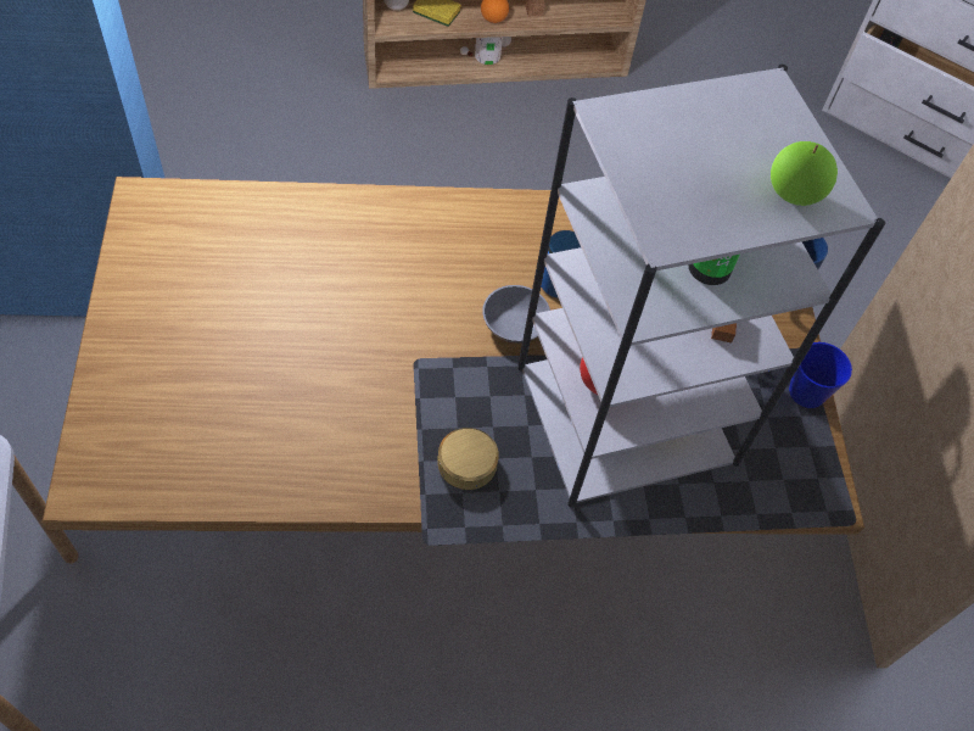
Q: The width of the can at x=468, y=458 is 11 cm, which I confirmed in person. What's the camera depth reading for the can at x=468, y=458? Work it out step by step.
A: True size = 11.0 cm, as given
Endpoints: (438, 458), (497, 458)
Size in the image = 497 - 438 = 59 px
Focal length ~ 1060 px
Depth = focal length * true size / size in the image = 1060 * 11.0 / 59 = 197.6 cm
